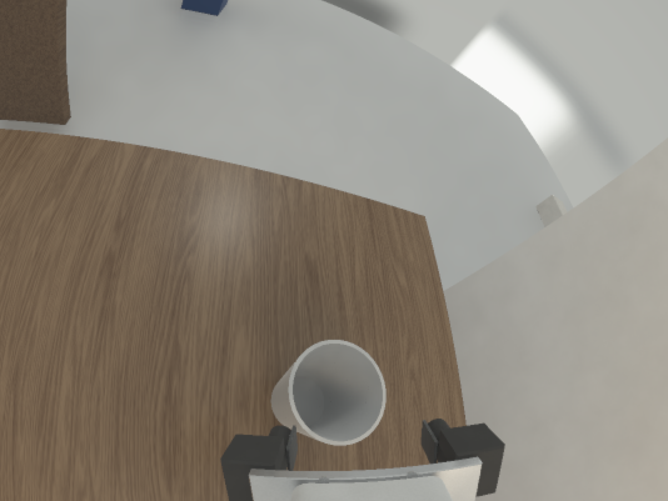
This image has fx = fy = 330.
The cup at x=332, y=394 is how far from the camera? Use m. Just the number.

0.279

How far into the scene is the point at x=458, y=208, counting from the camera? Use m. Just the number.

2.01

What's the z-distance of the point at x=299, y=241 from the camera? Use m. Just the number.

0.373

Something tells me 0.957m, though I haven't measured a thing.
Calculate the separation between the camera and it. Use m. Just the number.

0.373

